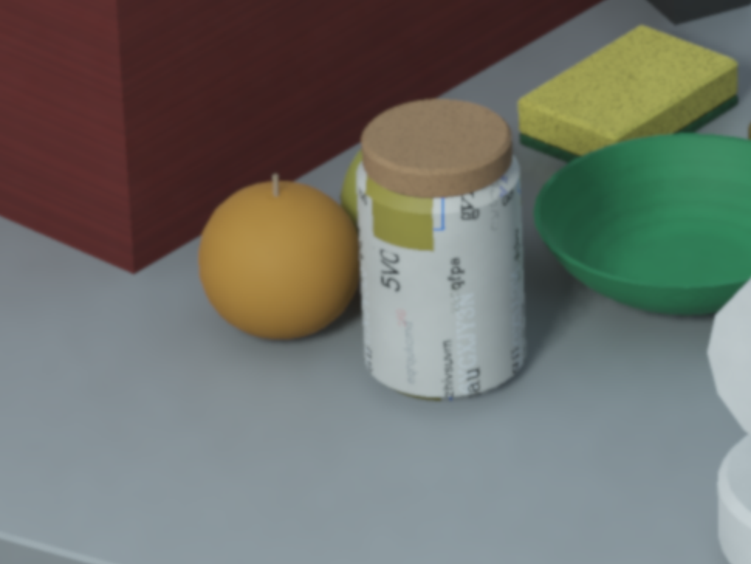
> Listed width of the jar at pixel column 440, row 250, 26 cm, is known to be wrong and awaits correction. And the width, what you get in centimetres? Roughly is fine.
7 cm.
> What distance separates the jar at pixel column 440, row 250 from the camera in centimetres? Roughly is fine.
298 cm.
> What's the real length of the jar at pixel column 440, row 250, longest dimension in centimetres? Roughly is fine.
14 cm.
